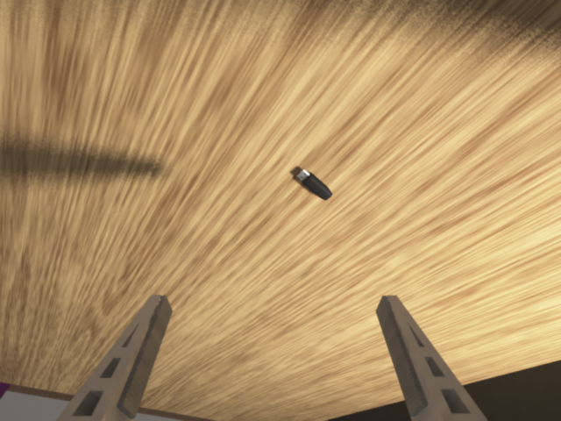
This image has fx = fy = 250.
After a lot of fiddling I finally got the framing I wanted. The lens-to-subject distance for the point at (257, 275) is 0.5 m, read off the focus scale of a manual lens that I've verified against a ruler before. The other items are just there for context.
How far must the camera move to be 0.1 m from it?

That comes to 0.4 m.

